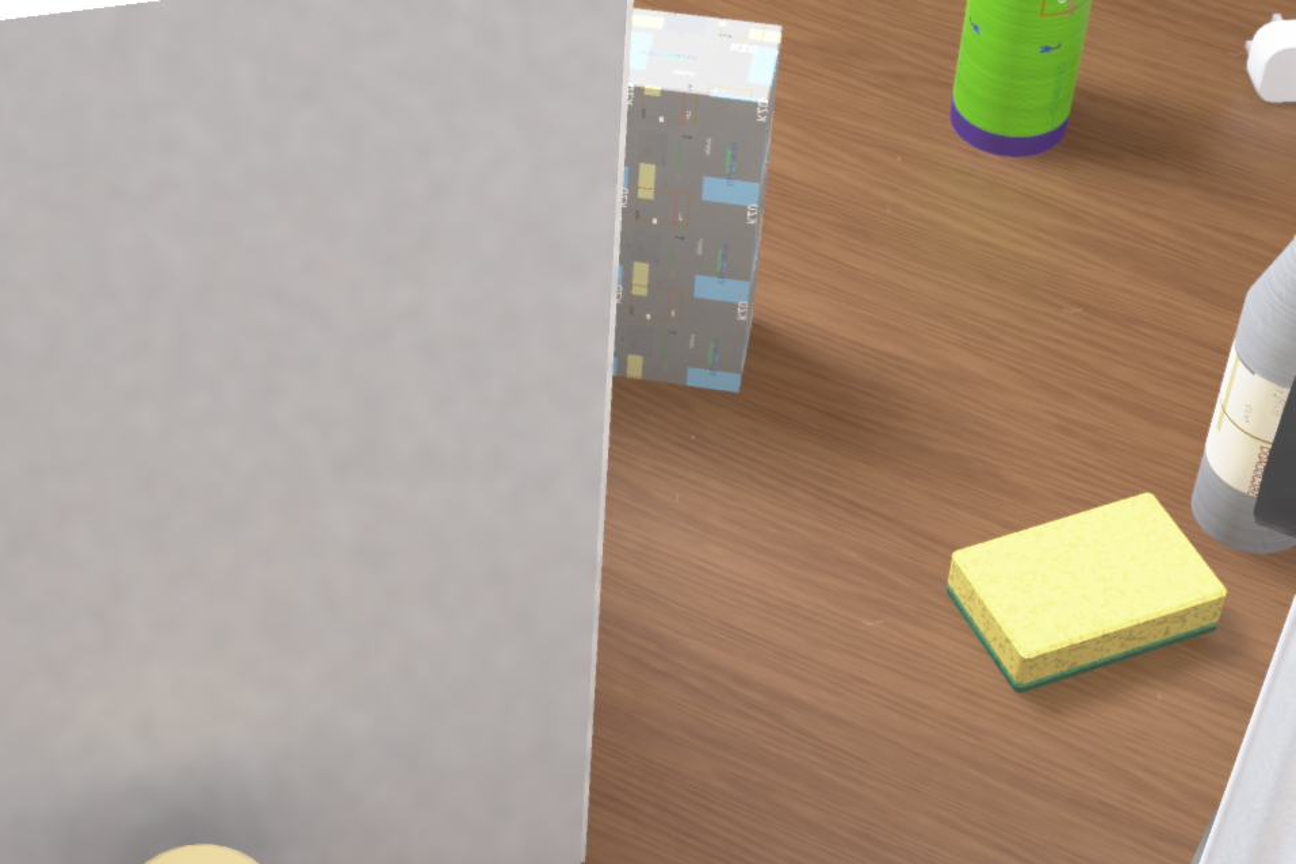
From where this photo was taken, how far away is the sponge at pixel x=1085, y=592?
1.4 m
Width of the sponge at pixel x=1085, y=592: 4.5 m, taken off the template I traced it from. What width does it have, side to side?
I think there's been a mix-up: it looks like 0.08 m, not 4.5 m.
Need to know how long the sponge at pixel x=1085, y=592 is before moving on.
0.12 m
